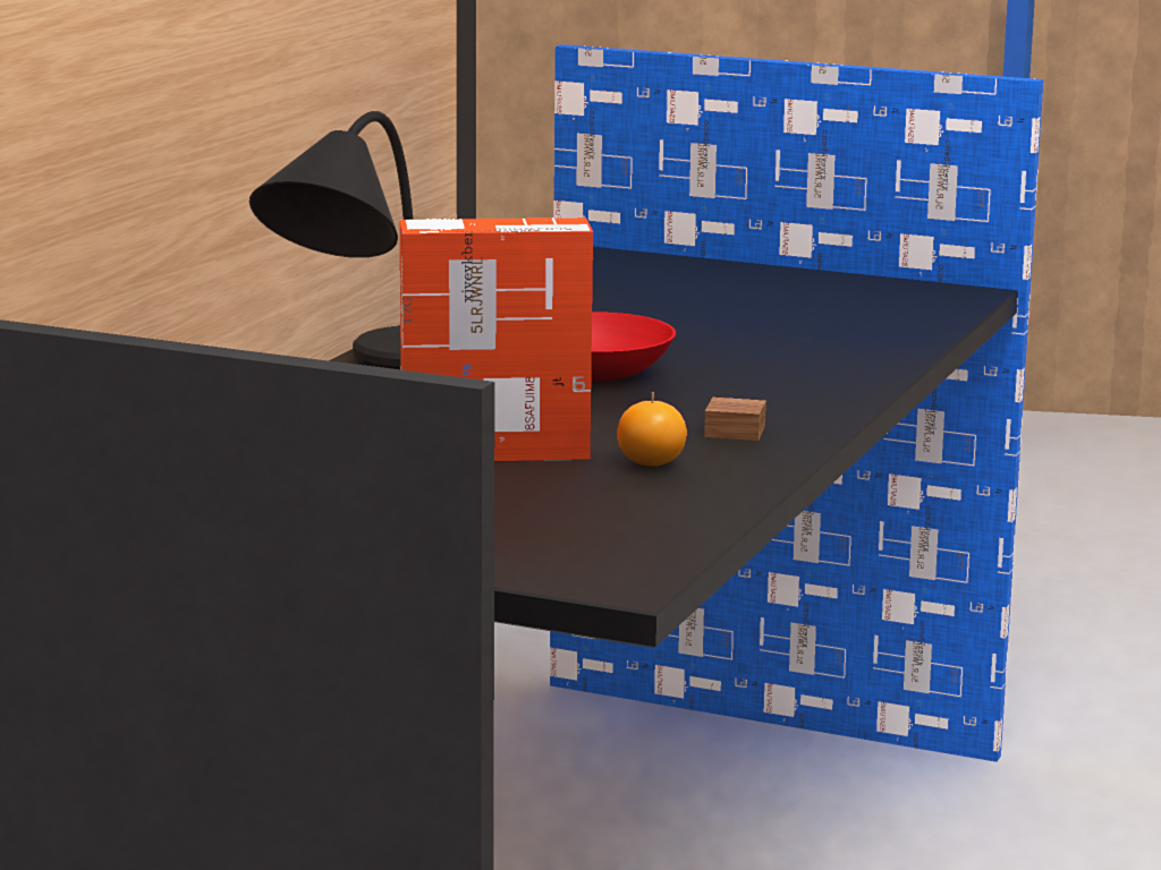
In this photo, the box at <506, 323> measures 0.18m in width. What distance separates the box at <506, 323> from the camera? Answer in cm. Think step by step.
Physical size = 18.0 cm, as given
Opposite edges: (400, 340), (591, 339)
Size in pixels = sqrt((591 - 400)^2 + (340 - 339)^2) = 191 px
Focal length ≈ 2620 px
Depth = focal length * physical size / size in pixels = 2620 * 18.0 / 191 = 246.9 cm
